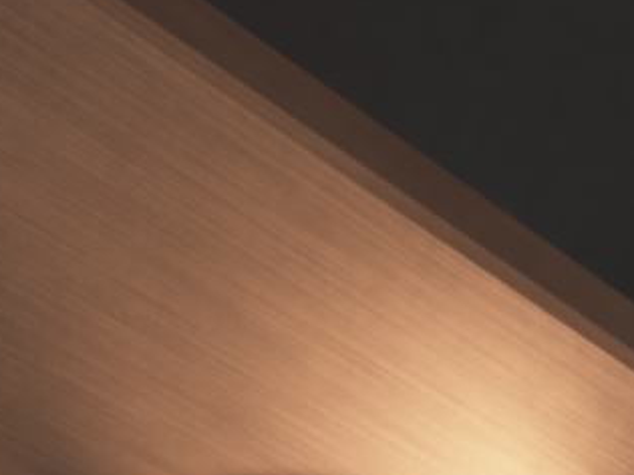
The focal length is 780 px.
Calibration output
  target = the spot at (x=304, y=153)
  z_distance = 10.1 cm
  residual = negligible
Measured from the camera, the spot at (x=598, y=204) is 88.4 cm away.
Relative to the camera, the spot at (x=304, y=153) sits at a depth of 10.1 cm.
